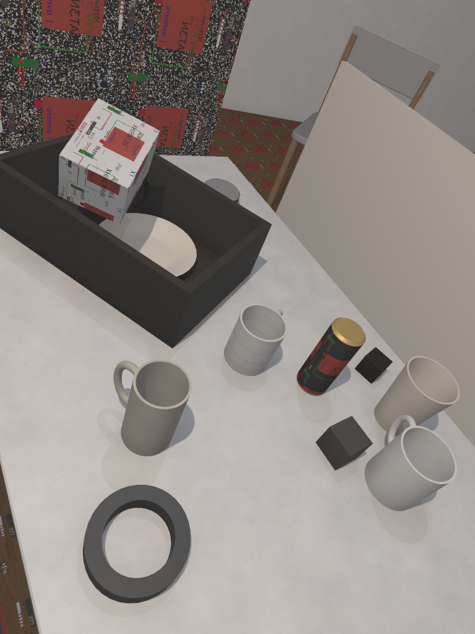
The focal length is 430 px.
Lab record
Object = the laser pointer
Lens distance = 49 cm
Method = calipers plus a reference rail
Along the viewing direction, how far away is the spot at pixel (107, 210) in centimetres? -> 68.1
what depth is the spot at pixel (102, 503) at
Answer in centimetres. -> 46.5
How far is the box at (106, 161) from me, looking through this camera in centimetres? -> 62.5
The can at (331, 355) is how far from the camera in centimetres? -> 62.2
